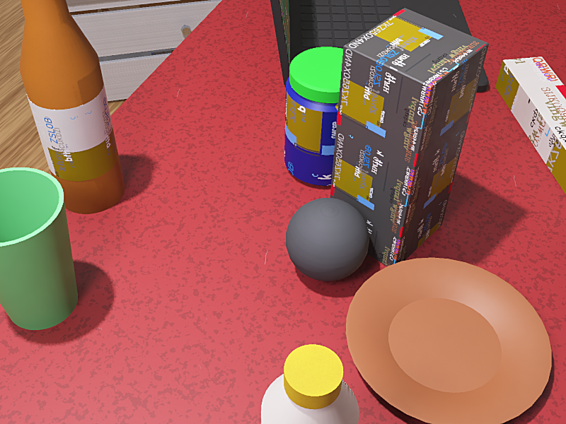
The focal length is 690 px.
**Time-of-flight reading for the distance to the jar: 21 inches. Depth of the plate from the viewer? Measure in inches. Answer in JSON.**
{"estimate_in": 18.7}

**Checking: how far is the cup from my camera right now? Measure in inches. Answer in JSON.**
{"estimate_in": 16.7}

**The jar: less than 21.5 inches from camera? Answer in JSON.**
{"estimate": true}

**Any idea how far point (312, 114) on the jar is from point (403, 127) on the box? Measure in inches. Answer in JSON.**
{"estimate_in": 4.4}

